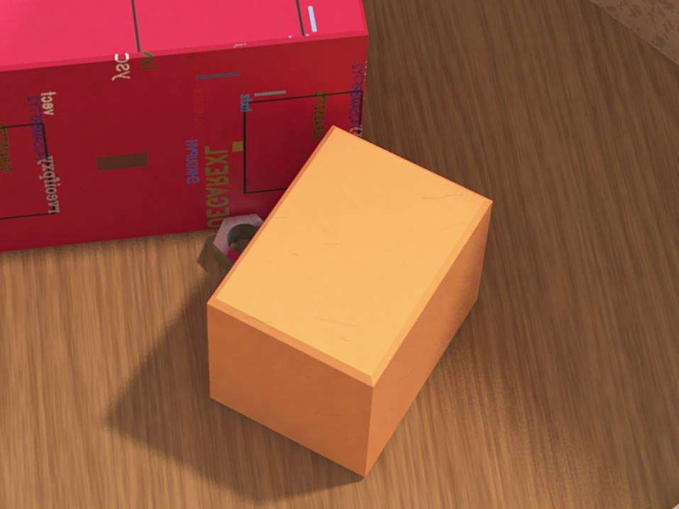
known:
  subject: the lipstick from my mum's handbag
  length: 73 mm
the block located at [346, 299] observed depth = 471 mm.
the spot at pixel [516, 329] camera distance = 519 mm.
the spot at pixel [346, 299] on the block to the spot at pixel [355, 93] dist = 50 mm.
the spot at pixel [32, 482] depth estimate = 494 mm.
